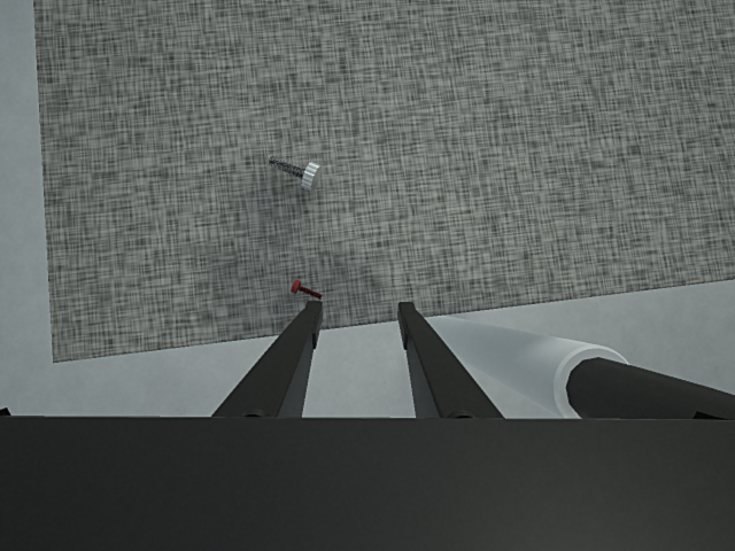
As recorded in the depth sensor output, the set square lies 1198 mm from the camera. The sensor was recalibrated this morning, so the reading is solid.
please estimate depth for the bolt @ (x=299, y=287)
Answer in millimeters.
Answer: Seen from the camera, the bolt @ (x=299, y=287) lies at a depth of 342 millimeters.
